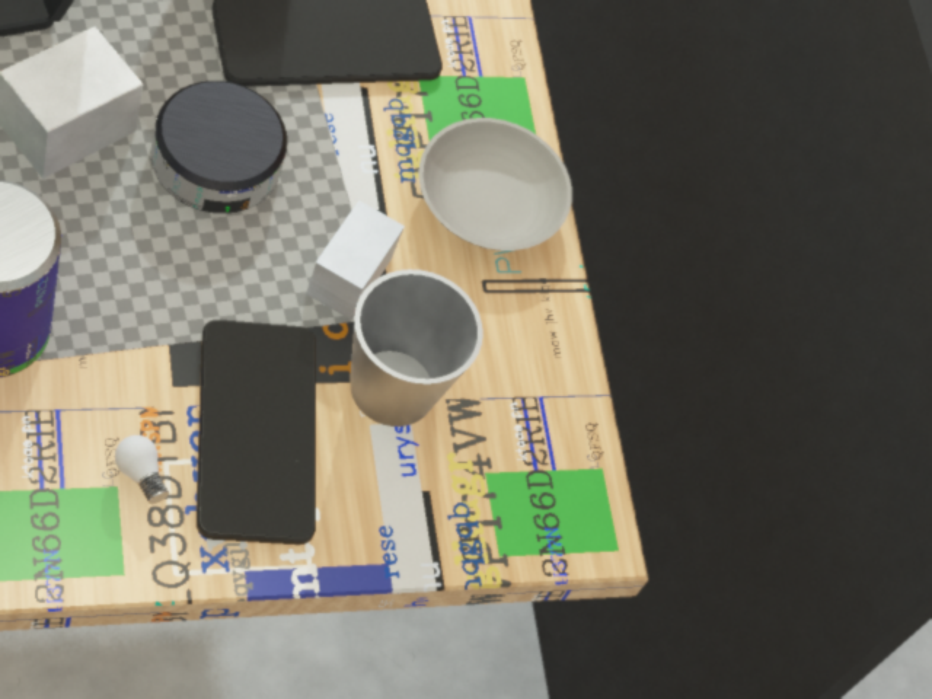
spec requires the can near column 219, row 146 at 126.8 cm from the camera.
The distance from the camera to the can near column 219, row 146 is 129.6 cm.
